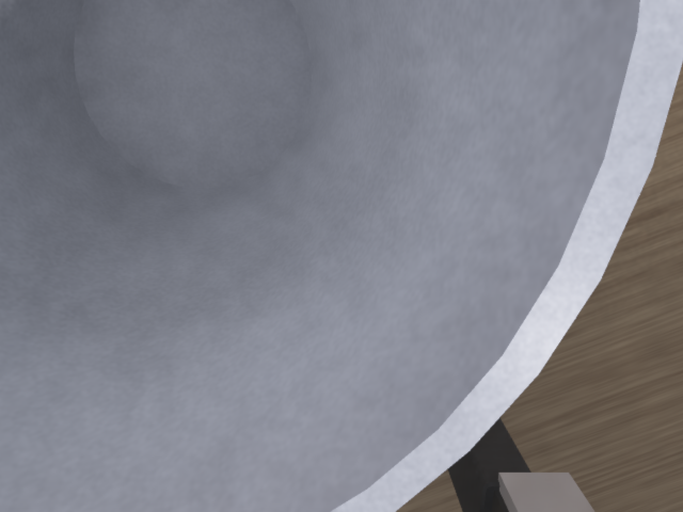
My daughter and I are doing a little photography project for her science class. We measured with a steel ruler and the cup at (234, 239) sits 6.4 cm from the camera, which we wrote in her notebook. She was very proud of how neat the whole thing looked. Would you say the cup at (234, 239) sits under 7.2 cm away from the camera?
Yes
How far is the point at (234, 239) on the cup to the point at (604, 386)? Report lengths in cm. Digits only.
9
